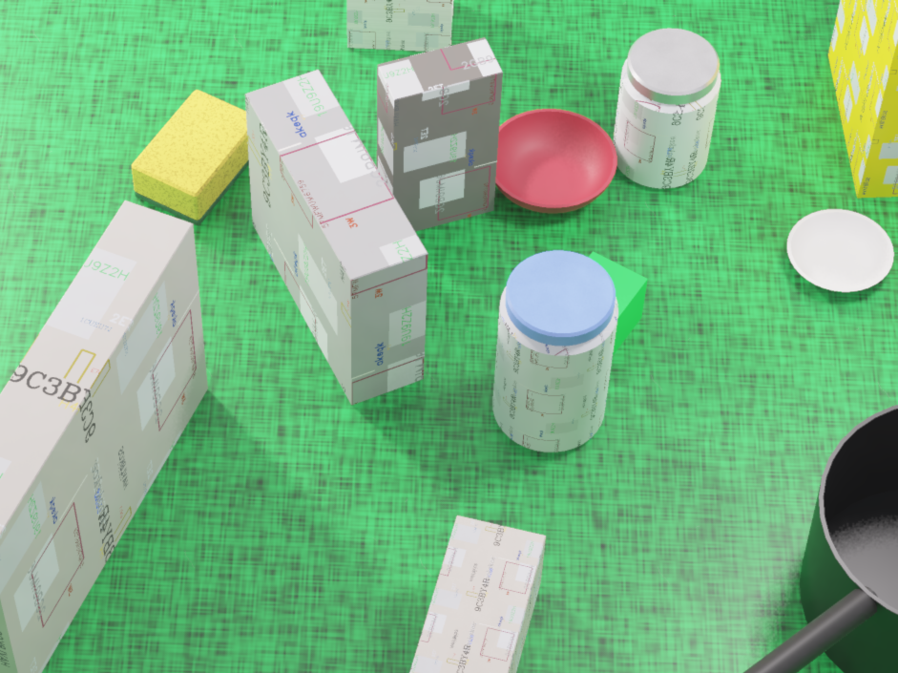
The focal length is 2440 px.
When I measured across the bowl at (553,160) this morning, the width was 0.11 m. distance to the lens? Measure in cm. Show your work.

Physical size ≈ 11.0 cm (your figure)
Opposite edges: (497, 157), (616, 165)
Size in pixels = √((616 - 497)² + (165 - 157)²) = 119 px
Depth = focal length · physical size / size in pixels = 2440 · 11.0 / 119 = 225.5 cm
